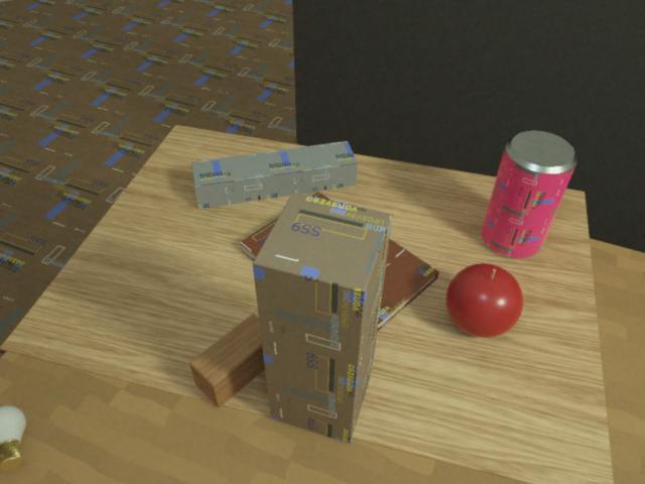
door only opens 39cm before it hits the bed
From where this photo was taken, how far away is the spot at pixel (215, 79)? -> approx. 203.8cm
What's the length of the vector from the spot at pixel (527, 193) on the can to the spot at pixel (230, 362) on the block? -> approx. 31.5cm
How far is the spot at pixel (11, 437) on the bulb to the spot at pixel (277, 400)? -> approx. 20.7cm
